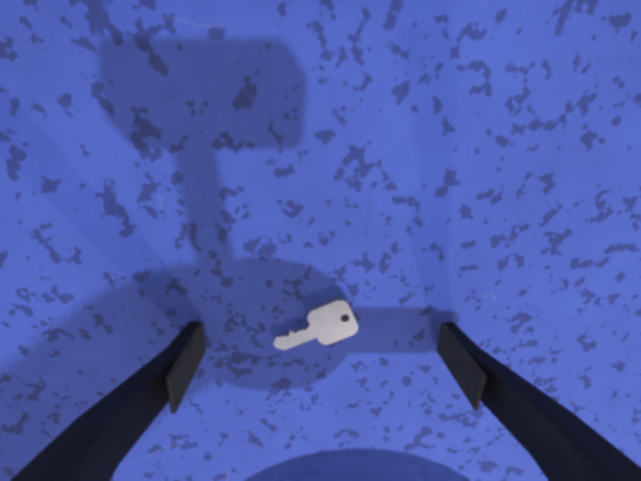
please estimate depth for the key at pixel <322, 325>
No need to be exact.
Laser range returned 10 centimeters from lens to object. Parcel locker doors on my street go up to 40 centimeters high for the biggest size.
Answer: 10 centimeters
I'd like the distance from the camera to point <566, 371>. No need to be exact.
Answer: approx. 11 centimeters
